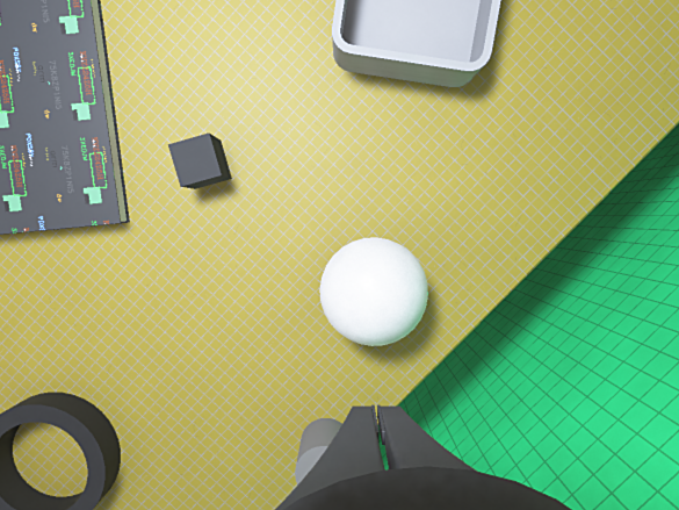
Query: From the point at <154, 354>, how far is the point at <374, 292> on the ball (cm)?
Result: 19.6 centimetres
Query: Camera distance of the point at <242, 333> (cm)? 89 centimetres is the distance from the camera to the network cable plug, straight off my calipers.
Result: 34.7 centimetres
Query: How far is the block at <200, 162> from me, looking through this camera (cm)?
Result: 30.5 centimetres
